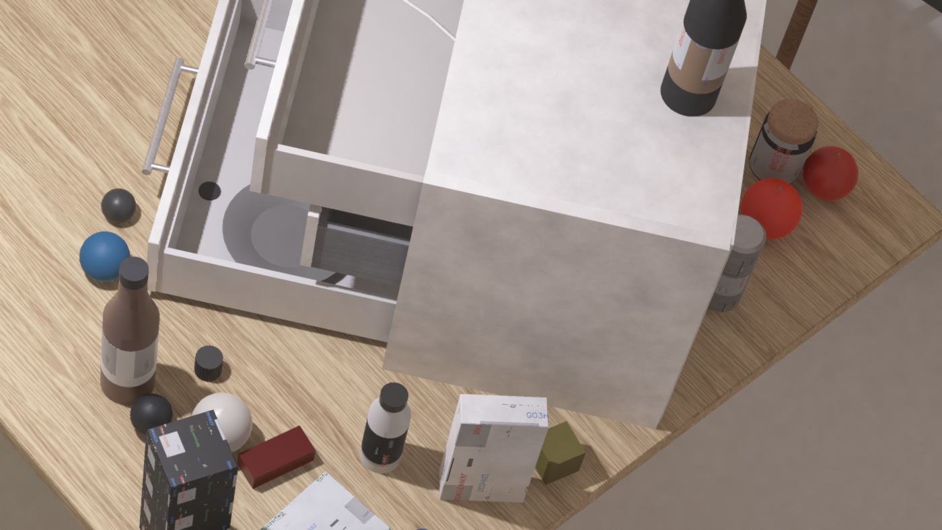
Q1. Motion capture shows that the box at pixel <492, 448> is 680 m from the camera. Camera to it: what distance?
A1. That 680 m doesn't fit this picture. I'd estimate 2.69 m.

